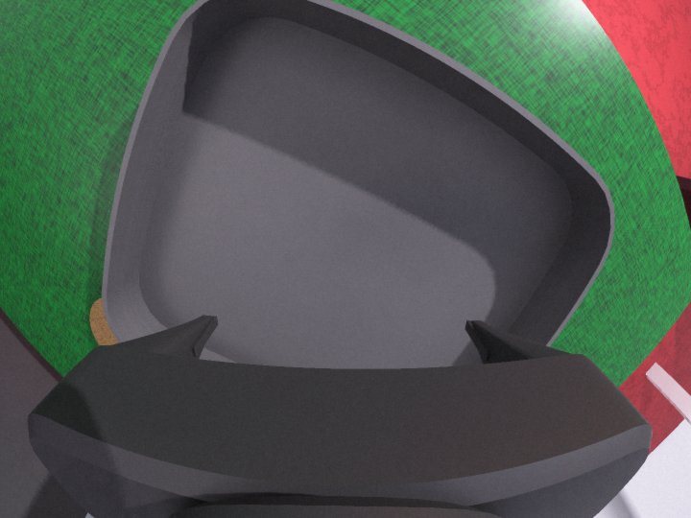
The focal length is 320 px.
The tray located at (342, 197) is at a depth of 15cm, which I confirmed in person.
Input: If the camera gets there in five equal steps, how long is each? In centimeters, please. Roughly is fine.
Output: 3cm
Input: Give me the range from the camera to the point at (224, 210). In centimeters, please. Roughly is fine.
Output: Around 15cm
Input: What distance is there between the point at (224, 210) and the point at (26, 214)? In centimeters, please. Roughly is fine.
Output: Around 18cm
